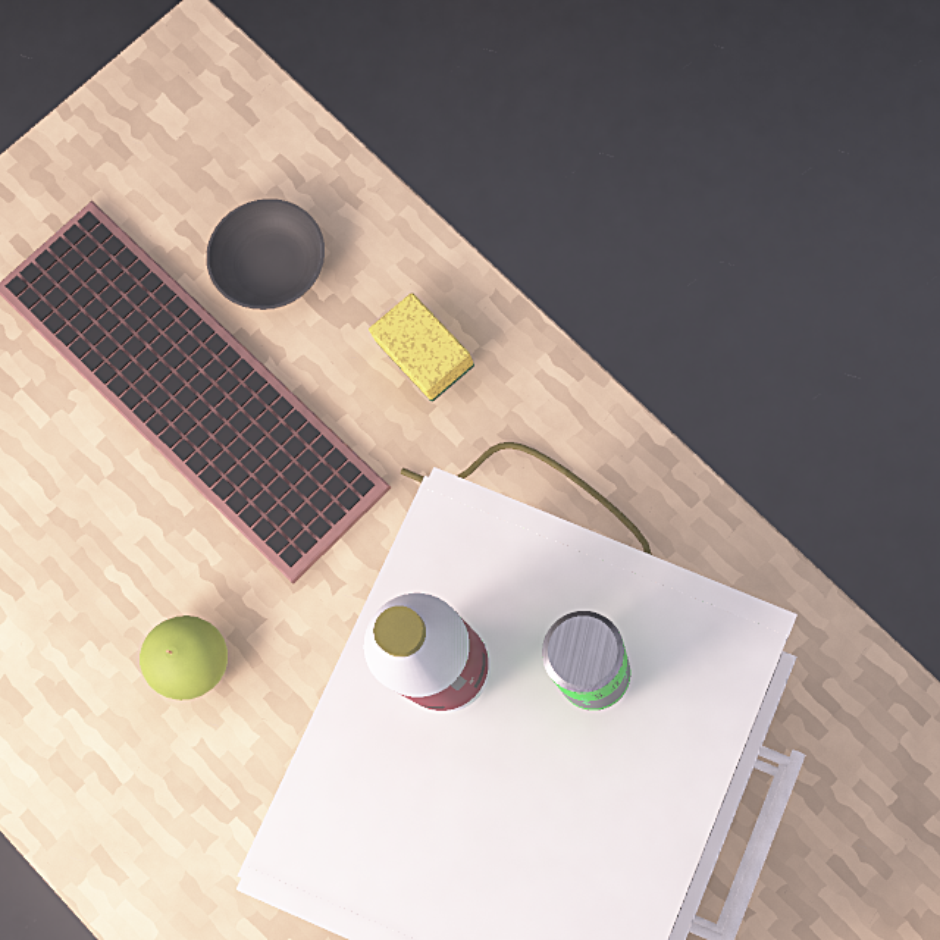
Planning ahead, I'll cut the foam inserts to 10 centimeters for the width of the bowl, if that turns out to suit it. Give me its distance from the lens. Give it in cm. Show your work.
Actual span ~ 11.6 cm
Endpoints: (223, 295), (306, 213)
Span in the image = sqrt((306 - 223)**2 + (295 - 213)**2) = 117 px
Focal length ~ 1500 px
Depth = focal length * actual span / span in the image = 1500 * 11.6 / 117 = 148.7 cm
